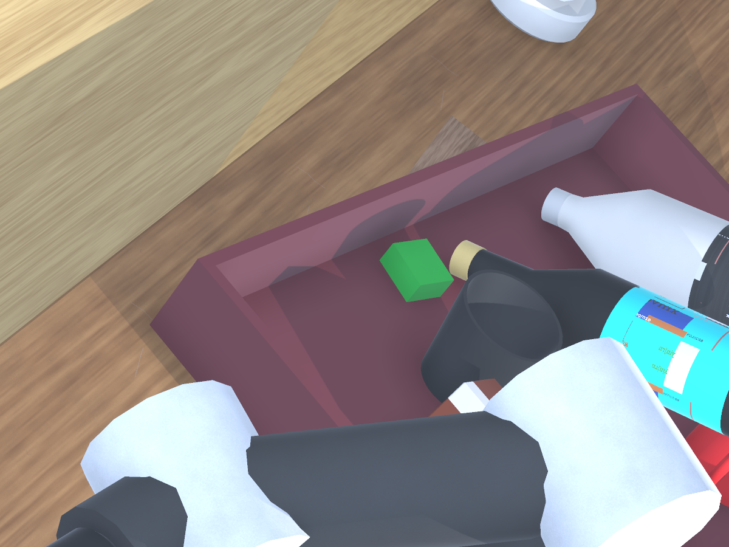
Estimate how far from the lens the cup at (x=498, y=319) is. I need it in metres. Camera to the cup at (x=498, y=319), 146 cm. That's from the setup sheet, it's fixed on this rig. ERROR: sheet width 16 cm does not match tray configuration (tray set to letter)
The range from the camera to the cup at (x=498, y=319) is 1.46 m.

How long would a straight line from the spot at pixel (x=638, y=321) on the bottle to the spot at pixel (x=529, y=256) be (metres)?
Going straight from the spot at pixel (x=638, y=321) on the bottle to the spot at pixel (x=529, y=256) covers 0.16 m.

